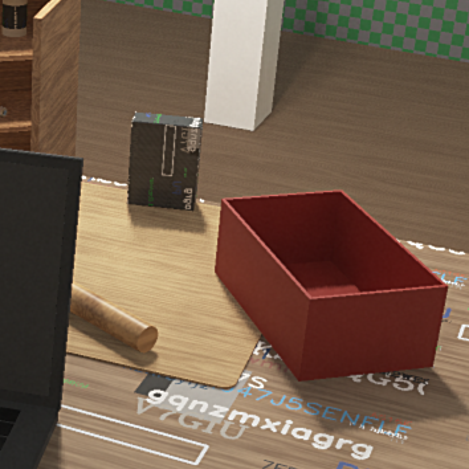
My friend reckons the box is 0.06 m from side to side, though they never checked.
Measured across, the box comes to 0.07 m.
